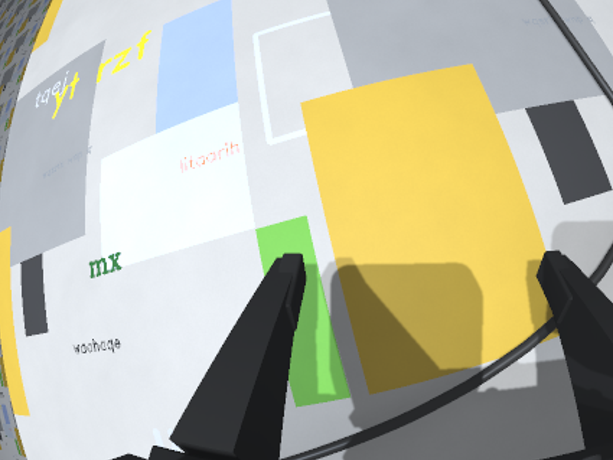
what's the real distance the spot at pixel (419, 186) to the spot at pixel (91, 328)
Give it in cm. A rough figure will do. around 16 cm
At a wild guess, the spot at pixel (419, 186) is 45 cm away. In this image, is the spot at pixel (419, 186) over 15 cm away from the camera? no
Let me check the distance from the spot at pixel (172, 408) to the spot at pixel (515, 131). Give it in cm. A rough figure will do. around 18 cm
